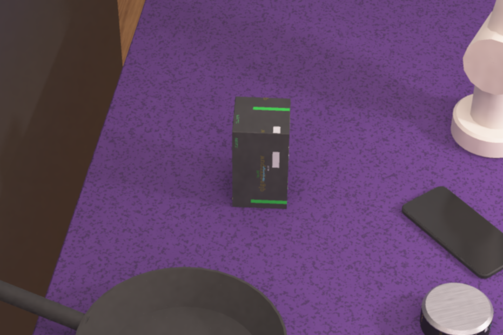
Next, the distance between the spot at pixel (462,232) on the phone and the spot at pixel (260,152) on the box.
0.9 feet

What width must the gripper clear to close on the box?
0.2 feet

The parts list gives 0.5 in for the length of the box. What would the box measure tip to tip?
That 0.5 in doesn't fit this picture. I'd estimate 0.5 feet.

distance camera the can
4.8 feet

